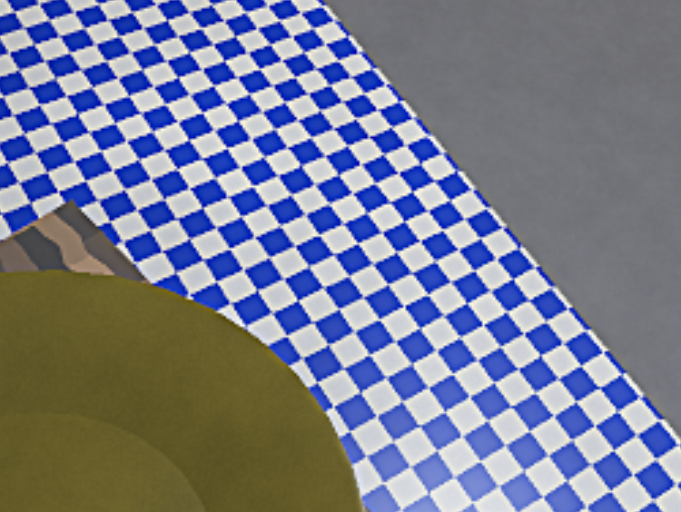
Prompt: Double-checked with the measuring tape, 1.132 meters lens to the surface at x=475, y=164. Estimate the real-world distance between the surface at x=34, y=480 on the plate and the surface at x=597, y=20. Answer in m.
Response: 1.17 meters.

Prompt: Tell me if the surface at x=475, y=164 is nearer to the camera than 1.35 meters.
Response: Yes.

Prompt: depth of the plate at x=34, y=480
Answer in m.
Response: 0.237 meters.

